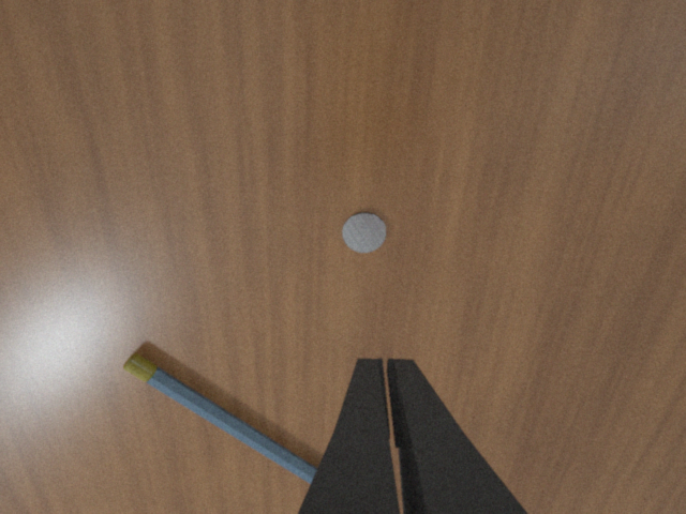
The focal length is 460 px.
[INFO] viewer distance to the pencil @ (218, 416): 23.1 cm
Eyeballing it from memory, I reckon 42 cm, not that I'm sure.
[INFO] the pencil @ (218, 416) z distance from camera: 23.1 cm
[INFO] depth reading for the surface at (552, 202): 18.3 cm
